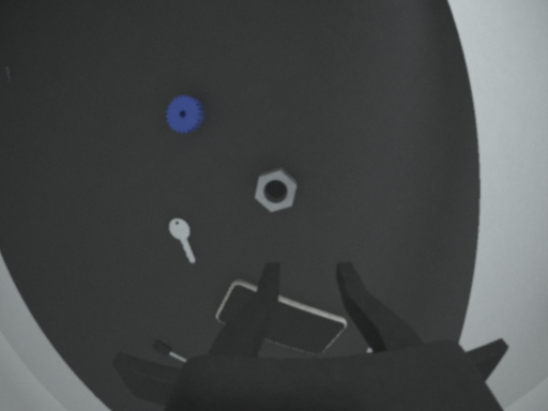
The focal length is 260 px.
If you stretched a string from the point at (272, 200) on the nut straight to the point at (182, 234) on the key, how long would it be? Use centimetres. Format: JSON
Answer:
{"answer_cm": 10.1}
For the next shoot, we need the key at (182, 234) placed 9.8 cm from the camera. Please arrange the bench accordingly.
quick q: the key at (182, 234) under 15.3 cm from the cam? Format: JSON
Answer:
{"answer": false}
